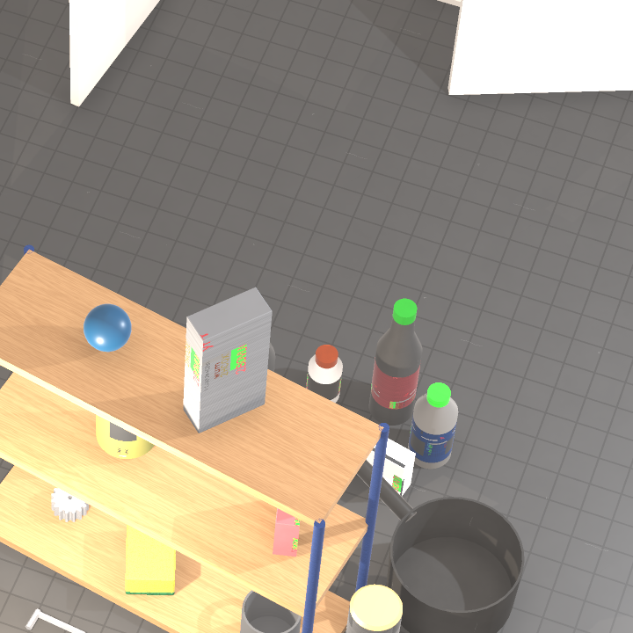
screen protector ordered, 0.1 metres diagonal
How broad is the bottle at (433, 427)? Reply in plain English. About 0.06 metres across.
